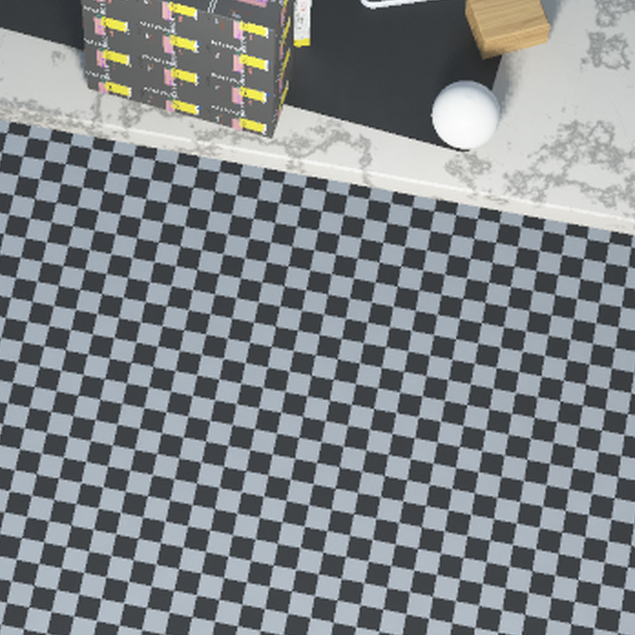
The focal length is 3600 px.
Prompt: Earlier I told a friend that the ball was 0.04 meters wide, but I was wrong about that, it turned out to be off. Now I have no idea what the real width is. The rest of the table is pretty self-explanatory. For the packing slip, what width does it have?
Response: 0.05 meters.

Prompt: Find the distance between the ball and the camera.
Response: 2.97 meters.

